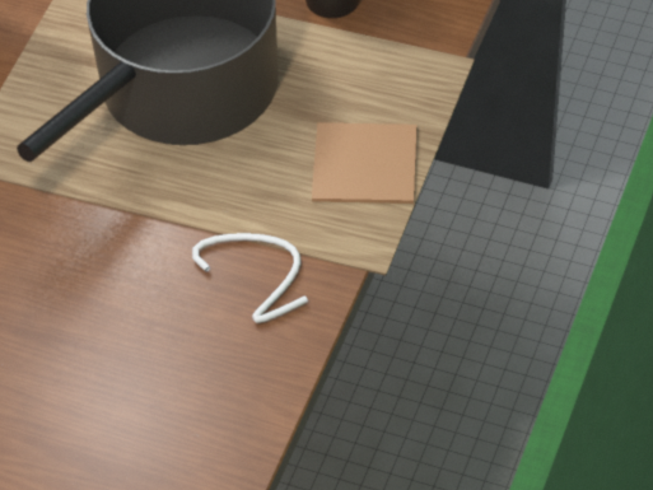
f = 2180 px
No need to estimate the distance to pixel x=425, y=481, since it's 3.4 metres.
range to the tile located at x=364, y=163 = 2.8 metres.
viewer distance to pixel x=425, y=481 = 3.4 metres.
